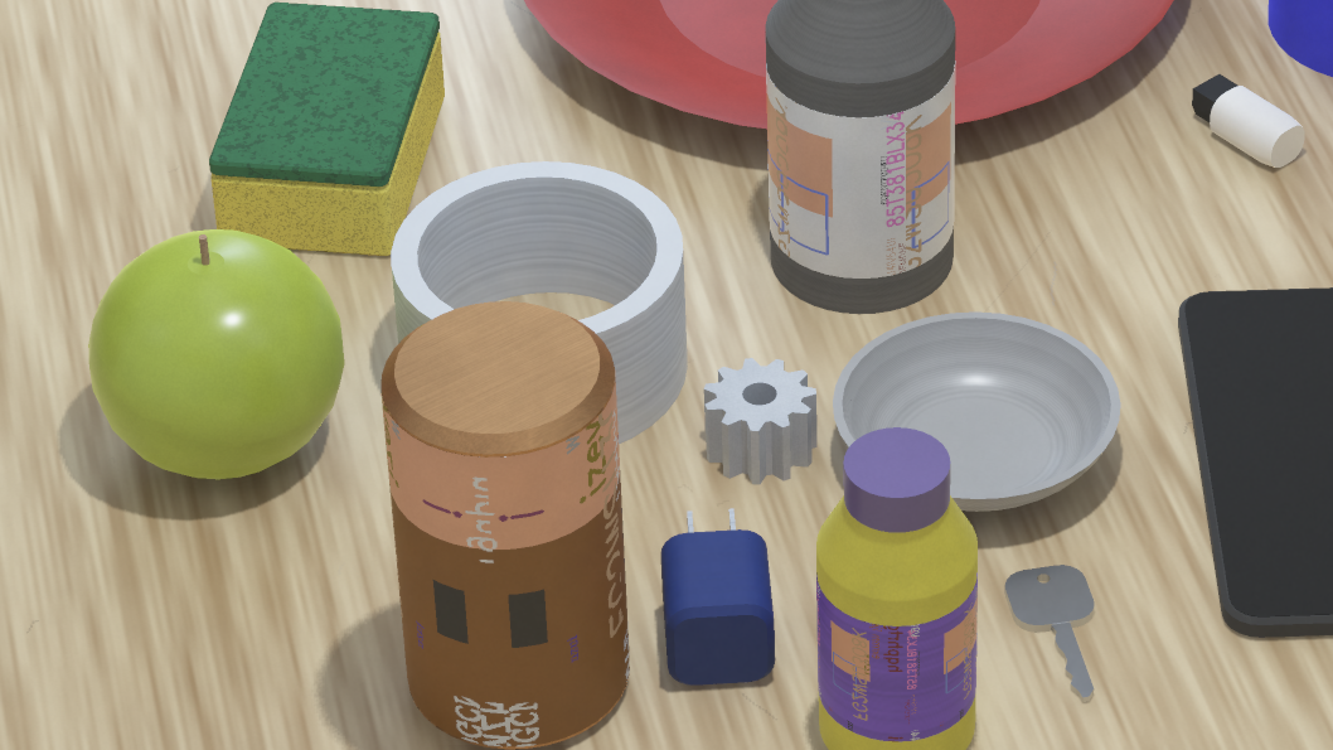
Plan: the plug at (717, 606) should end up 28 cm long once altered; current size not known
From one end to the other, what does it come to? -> Approximately 5 cm.
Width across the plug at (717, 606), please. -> Approximately 3 cm.
